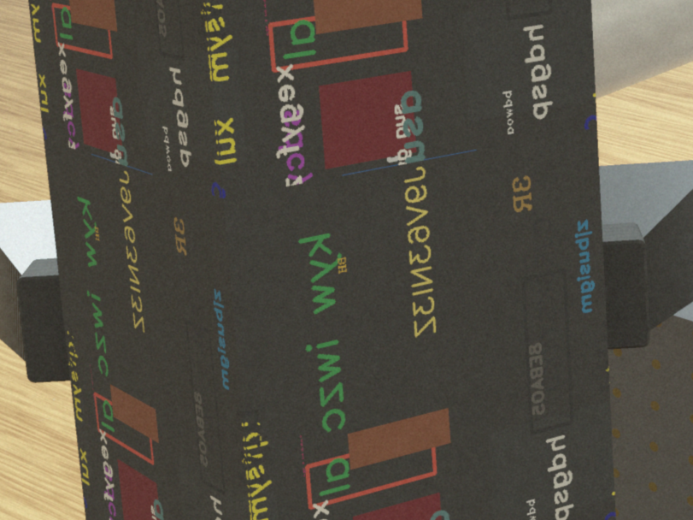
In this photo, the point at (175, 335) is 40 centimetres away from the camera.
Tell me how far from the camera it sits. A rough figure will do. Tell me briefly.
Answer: 40 centimetres.
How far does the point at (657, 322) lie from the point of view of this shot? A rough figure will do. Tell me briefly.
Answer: It's 47 centimetres away.
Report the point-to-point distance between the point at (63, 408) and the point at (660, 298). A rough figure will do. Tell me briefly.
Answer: It comes to 237 centimetres.
